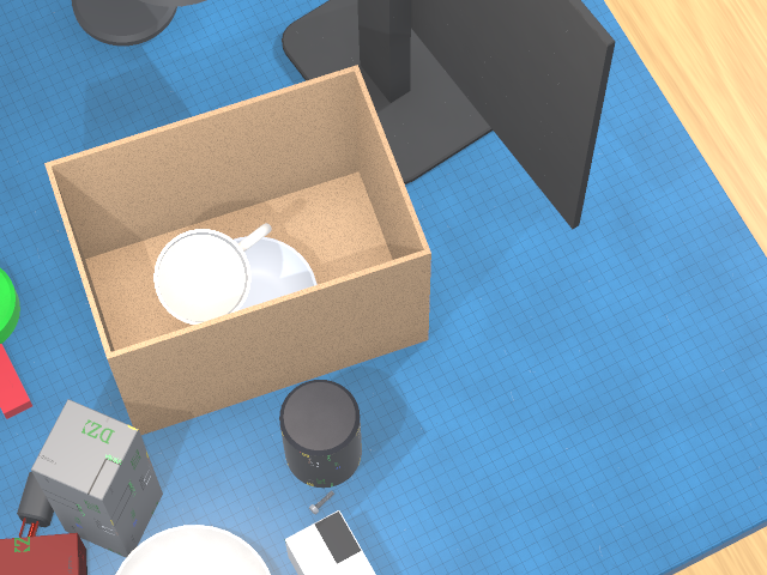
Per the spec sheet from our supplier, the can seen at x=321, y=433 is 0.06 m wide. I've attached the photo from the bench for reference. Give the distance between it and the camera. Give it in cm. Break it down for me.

Real size = 6.0 cm, as given
Opposite edges: (281, 435), (359, 431)
Size in pixels = √((359 − 281)² + (435 − 431)²) = 78 px
Focal length ≈ 2080 px
Depth = focal length × real size ÷ size in pixels = 2080 × 6.0 ÷ 78 = 160.0 cm
